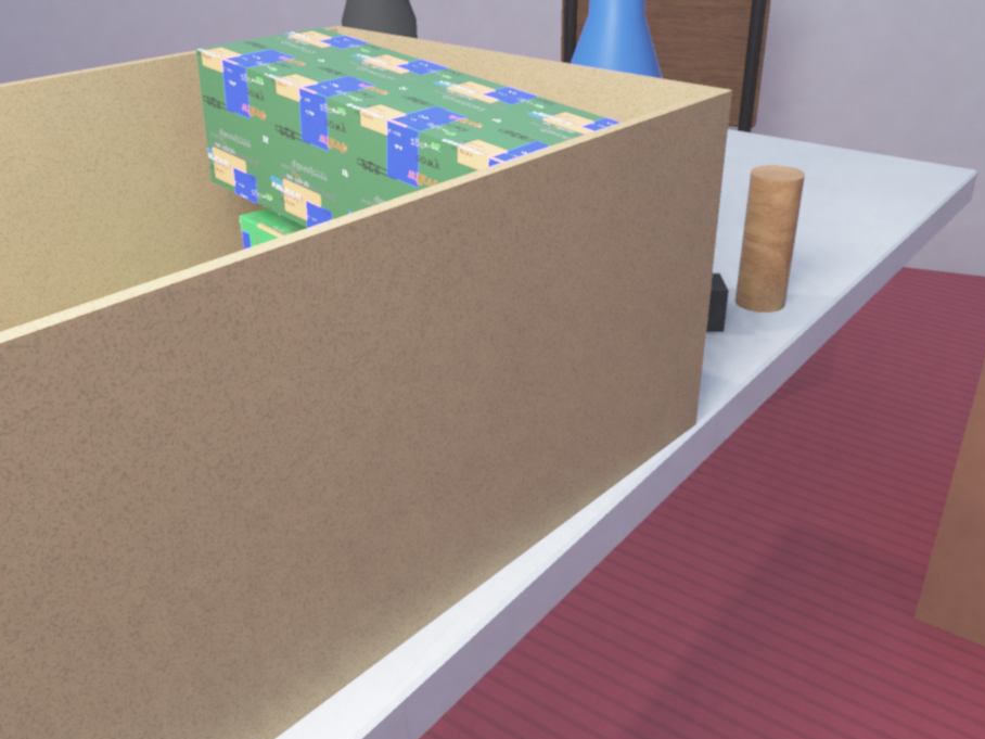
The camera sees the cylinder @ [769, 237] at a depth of 60.5 cm.
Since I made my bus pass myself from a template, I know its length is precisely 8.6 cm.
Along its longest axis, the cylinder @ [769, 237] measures 9.2 cm.
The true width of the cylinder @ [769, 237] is 3.1 cm.
